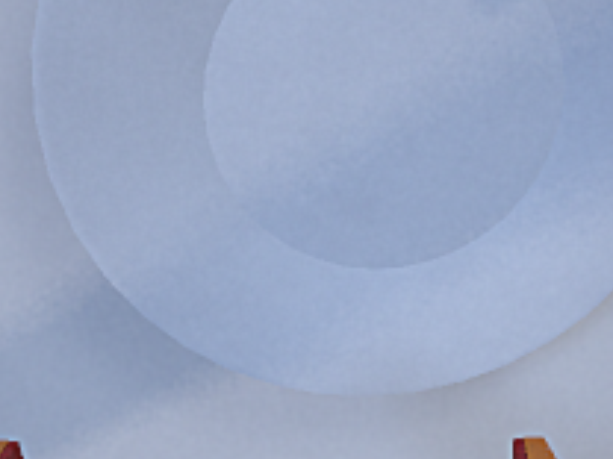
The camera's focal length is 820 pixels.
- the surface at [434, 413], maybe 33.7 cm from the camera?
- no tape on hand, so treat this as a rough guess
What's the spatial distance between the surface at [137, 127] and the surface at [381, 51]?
7 cm.
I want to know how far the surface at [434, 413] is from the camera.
30.7 cm.
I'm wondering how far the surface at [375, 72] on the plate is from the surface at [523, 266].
8 cm.
